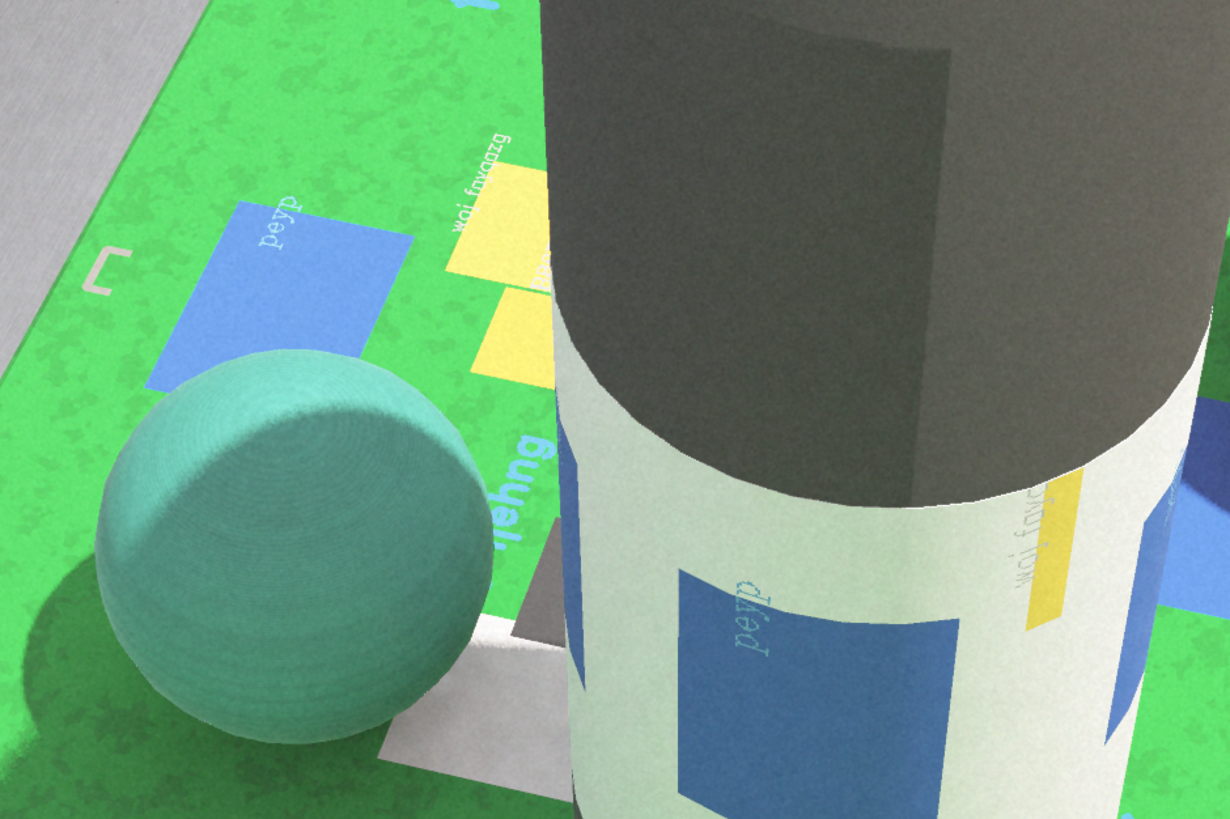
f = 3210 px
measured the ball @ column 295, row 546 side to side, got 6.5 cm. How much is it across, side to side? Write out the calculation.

Real size ≈ 6.5 cm (given)
Answer: 6.5 cm
